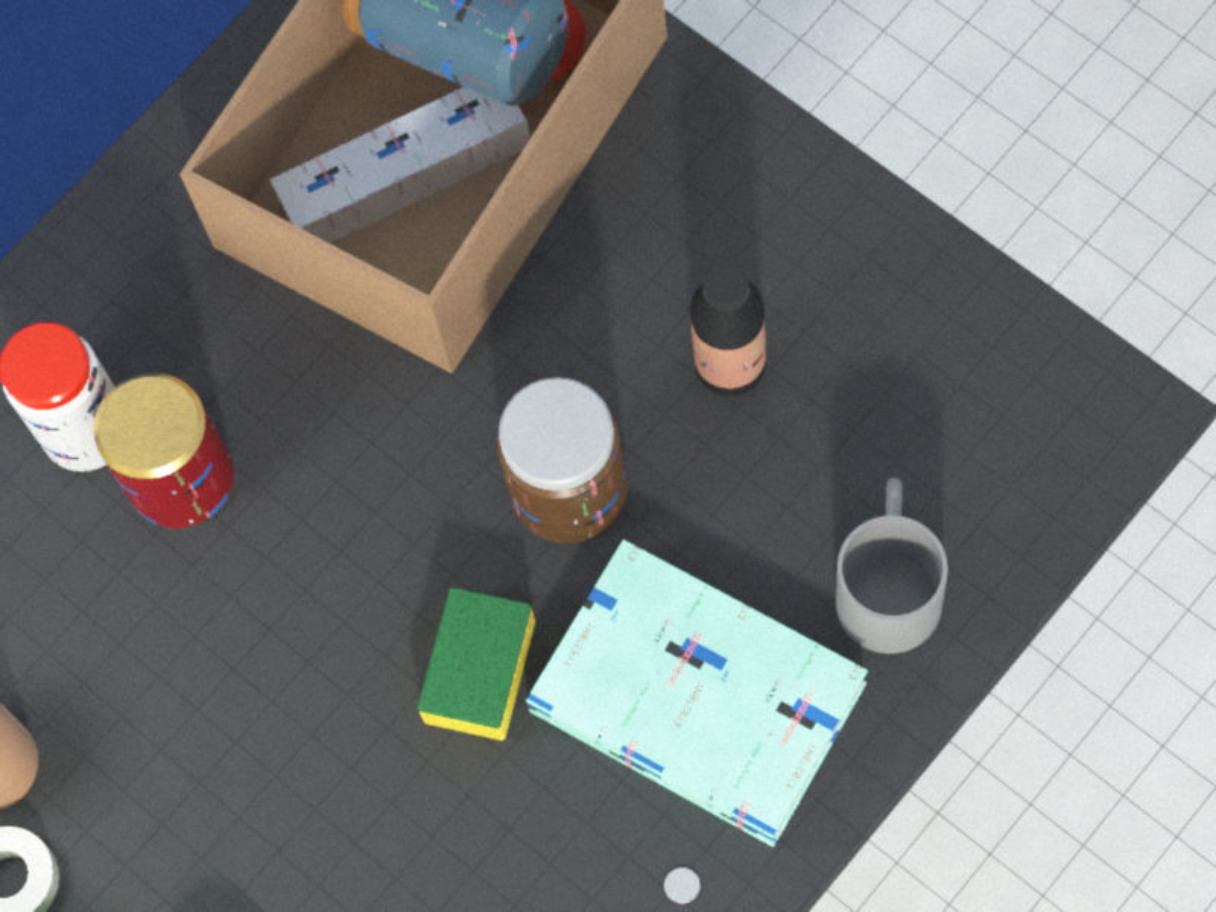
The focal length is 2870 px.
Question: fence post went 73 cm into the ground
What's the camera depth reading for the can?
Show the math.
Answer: Actual size: about 7.1 cm
Opposite edges: (116, 477), (212, 424)
Apparent size = sqrt((212 - 116)^2 + (477 - 424)^2) = 110 px
Depth = focal length * actual size / apparent size = 2870 * 7.1 / 110 = 185.2 cm
